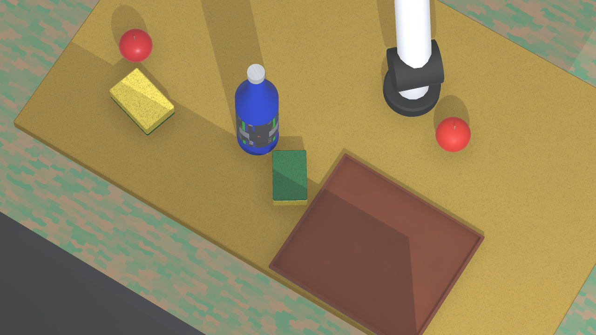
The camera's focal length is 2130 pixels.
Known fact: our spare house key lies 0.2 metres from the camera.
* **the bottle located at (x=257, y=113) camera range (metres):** 3.66
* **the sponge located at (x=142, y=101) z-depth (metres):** 3.84
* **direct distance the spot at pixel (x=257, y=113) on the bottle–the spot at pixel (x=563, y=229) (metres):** 0.6
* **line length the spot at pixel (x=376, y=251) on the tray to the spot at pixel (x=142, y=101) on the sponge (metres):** 0.5
